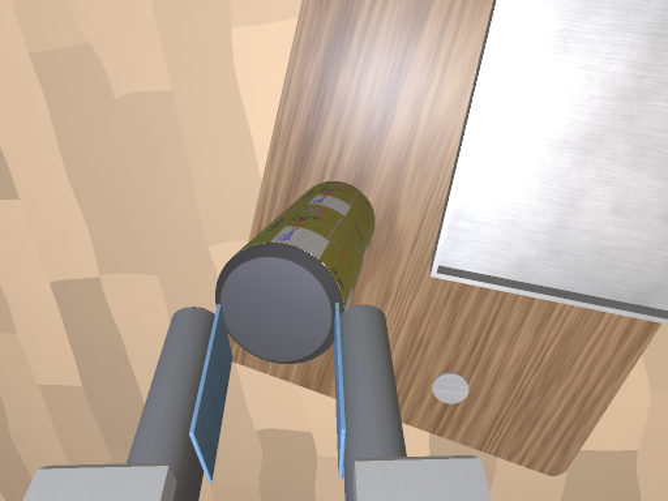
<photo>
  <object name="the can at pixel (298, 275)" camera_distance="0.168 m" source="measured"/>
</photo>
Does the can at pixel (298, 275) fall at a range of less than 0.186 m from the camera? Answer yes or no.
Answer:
yes
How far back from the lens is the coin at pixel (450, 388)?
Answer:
That's 0.323 m.
